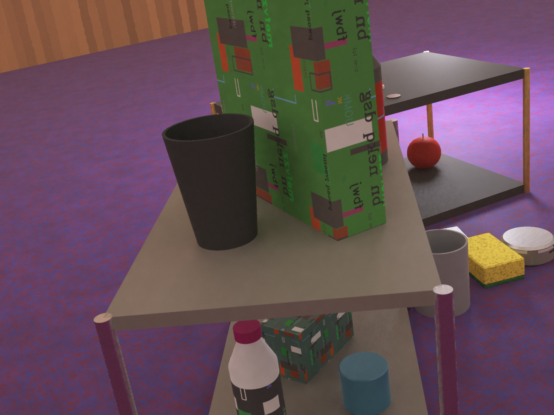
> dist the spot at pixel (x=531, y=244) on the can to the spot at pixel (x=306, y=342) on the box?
0.448 m.
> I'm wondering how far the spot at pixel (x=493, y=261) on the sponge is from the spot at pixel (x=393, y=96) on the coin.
0.346 m.
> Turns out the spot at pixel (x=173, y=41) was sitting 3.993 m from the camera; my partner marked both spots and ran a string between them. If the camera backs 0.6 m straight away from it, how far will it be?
4.593 m.
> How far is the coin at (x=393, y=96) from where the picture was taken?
1.247 m.
